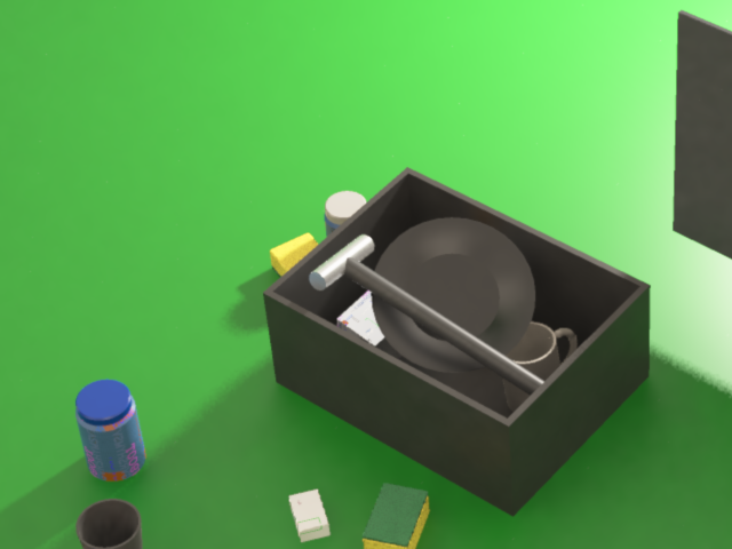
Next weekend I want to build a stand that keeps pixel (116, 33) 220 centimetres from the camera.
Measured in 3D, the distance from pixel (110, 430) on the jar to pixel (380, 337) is 38 centimetres.
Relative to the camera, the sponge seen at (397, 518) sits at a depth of 290 centimetres.
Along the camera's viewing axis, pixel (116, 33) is 372 centimetres out.
